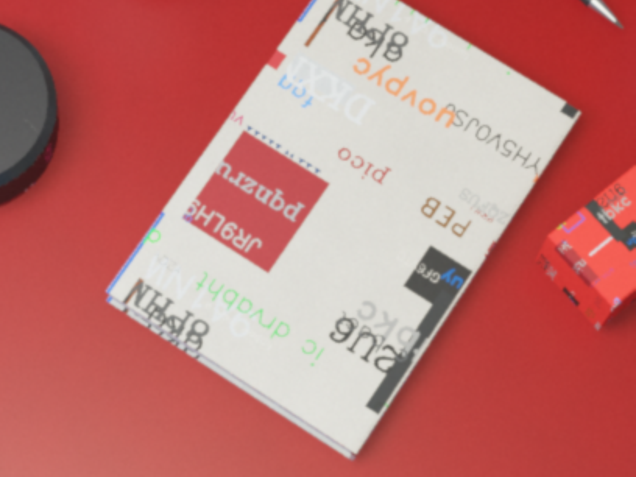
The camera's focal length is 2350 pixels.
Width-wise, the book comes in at 13 centimetres.
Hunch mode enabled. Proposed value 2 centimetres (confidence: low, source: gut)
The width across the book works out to 13 centimetres.
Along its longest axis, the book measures 19 centimetres.
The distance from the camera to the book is 105 centimetres.
